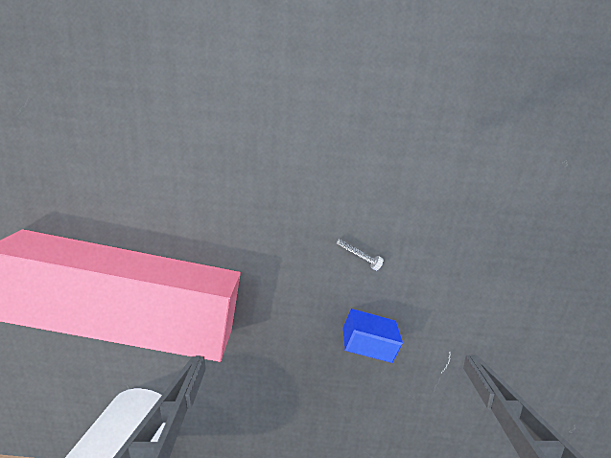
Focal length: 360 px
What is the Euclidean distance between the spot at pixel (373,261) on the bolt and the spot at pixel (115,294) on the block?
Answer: approximately 166 mm
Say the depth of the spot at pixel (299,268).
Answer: approximately 249 mm
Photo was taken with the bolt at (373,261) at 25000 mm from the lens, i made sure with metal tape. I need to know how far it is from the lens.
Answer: Roughly 238 mm. The 25000 mm figure must have the wrong number or unit.
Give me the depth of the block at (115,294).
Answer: approximately 223 mm
